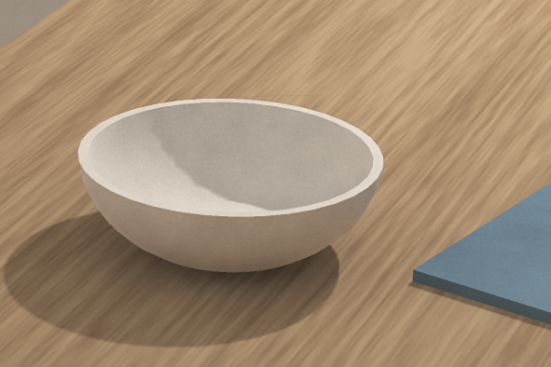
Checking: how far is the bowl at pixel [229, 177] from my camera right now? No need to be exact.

roughly 83 cm

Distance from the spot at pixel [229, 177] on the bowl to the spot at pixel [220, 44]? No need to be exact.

roughly 14 cm

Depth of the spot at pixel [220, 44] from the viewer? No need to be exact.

roughly 96 cm

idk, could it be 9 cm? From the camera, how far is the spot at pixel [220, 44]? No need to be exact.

roughly 96 cm

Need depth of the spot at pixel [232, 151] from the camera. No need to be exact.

roughly 83 cm

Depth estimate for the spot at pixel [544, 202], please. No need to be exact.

roughly 83 cm

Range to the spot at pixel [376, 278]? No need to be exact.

roughly 78 cm

